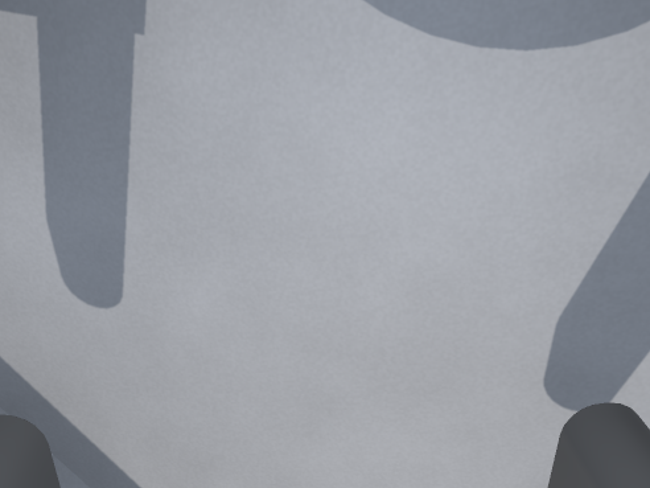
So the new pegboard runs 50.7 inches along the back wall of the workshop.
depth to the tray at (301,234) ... 3.6 inches.
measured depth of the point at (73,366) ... 4.5 inches.
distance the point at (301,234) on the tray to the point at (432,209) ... 0.8 inches.
